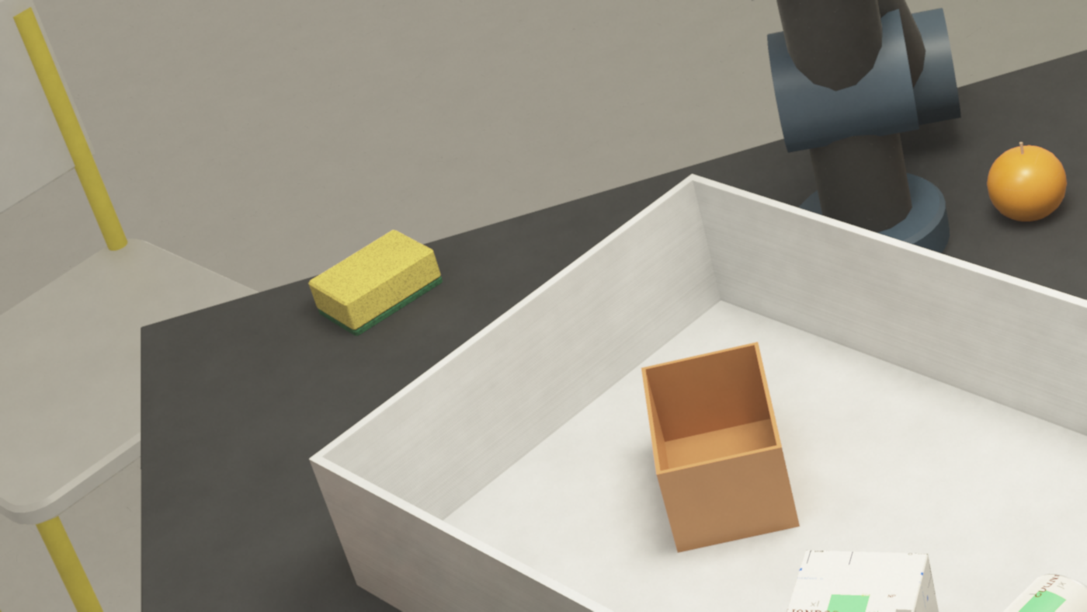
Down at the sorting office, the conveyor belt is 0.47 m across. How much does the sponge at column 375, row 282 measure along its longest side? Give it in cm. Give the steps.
Depth ≈ 190.1 cm
Edges: (322, 315), (430, 249)
Size in the image = √((430 − 322)² + (315 − 249)²) = 127 px
Focal length ≈ 2200 px
Physical size = depth × size in the image / focal length = 190.1 × 127 / 2200 = 11.0 cm
